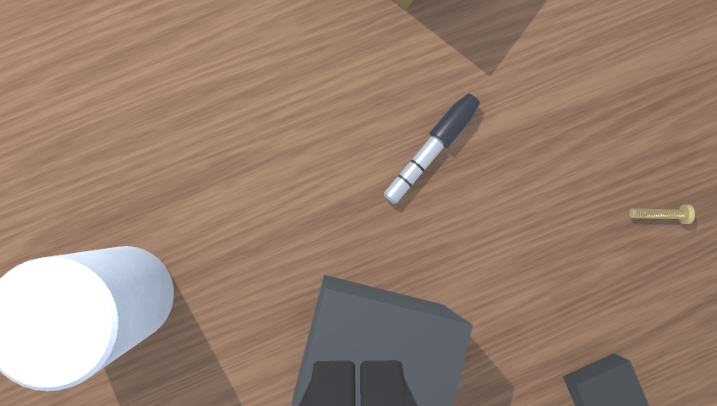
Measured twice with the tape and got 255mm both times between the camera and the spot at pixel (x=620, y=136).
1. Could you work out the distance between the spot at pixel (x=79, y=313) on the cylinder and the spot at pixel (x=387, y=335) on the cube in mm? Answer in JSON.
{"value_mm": 89}
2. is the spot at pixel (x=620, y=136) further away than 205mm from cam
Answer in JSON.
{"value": true}
